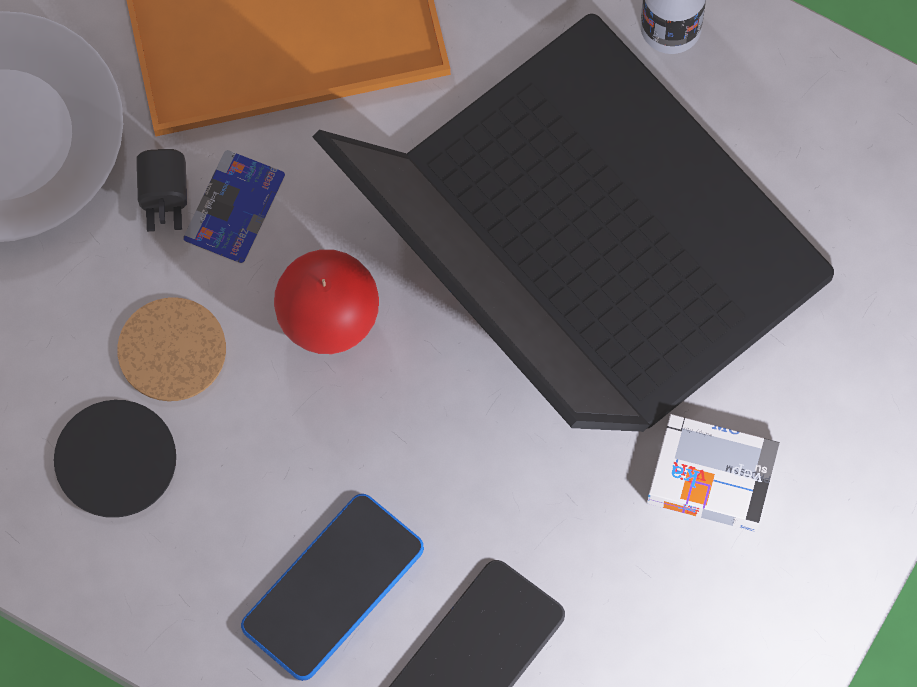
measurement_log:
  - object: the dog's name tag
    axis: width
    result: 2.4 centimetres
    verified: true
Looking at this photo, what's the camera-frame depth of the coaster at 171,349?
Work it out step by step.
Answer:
True size ≈ 8.6 cm
Opposite edges: (117, 349), (225, 349)
Size in pixels = 225 − 117 = 108 px
Focal length ≈ 3150 px
Depth = focal length × true size / size in pixels = 3150 × 8.6 / 108 = 250.8 cm
